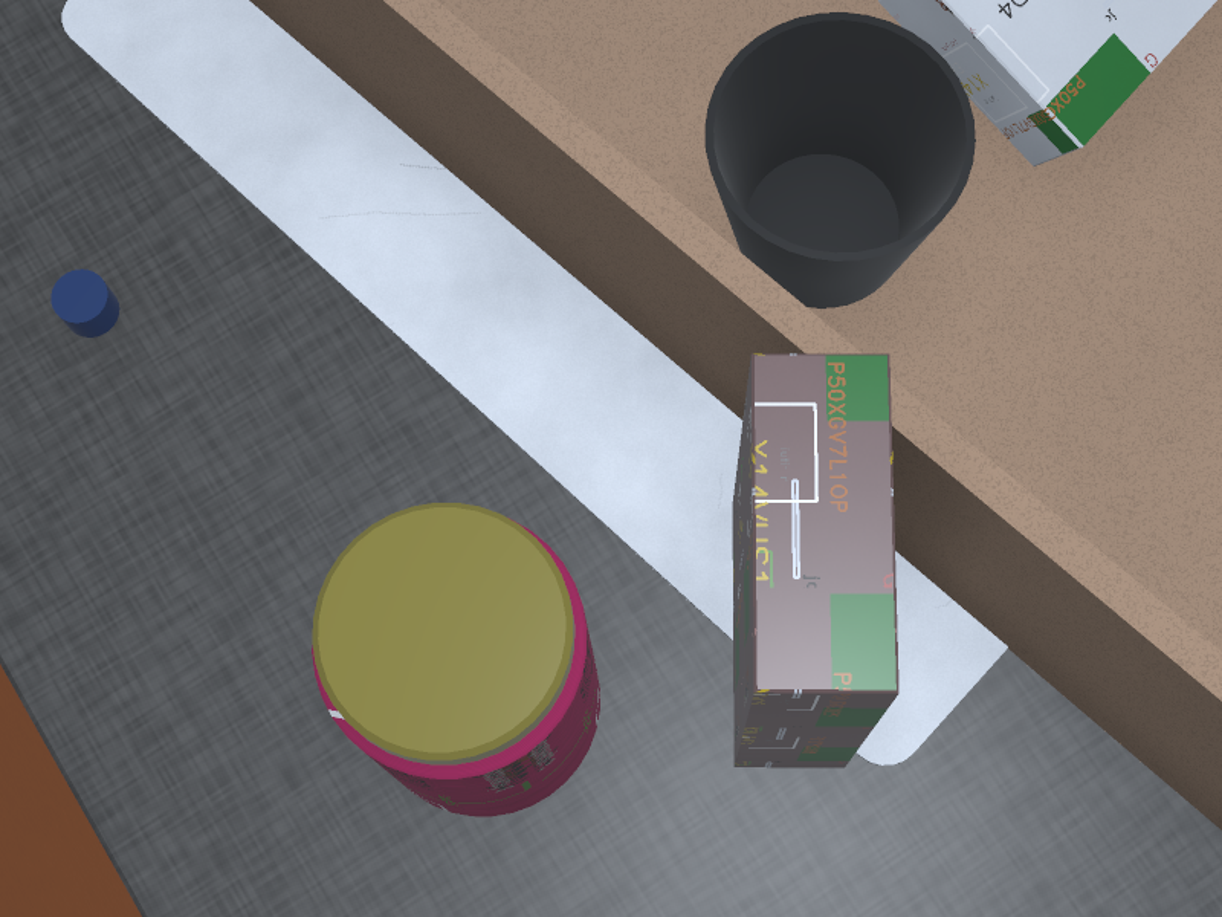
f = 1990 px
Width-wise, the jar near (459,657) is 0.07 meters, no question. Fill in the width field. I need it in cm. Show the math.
Real span ≈ 7.0 cm (your figure)
There's nothing to calculate: the width is 7.0 cm.
